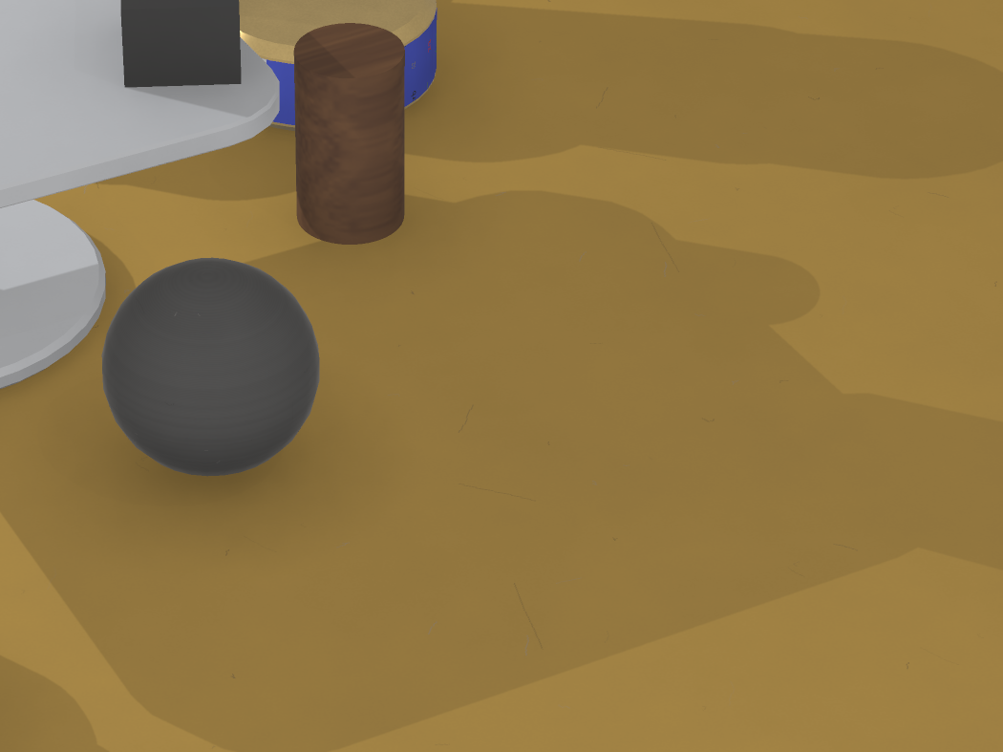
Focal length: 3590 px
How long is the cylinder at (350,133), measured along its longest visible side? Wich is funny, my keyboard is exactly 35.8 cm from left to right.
7.5 cm
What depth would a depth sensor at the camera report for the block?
111.3 cm
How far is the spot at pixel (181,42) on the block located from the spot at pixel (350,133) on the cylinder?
9.9 cm
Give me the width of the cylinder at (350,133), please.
3.7 cm
